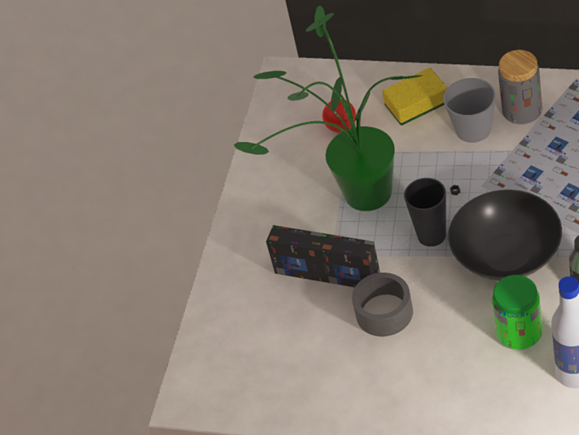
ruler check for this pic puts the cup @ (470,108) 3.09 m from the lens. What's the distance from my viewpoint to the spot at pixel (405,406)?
2.73 m from the camera.
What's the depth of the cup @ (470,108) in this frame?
3.09 m, as you mentioned.
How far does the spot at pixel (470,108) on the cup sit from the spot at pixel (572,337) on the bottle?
I get 0.63 m.
